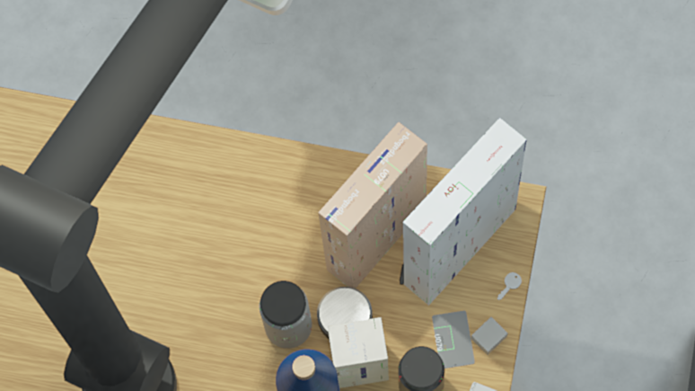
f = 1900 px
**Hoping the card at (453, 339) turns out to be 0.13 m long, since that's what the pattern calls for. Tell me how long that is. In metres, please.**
Along its longest axis, the card at (453, 339) measures 0.08 m.

